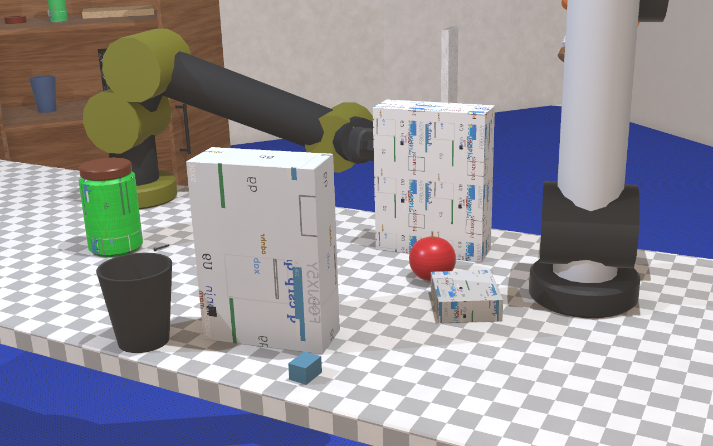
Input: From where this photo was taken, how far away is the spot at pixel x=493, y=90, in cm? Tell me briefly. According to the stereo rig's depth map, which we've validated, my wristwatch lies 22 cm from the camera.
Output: The camera is 528.8 cm from the spot at pixel x=493, y=90.
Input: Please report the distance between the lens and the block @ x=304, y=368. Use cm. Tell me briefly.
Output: Depth: 88.6 cm.
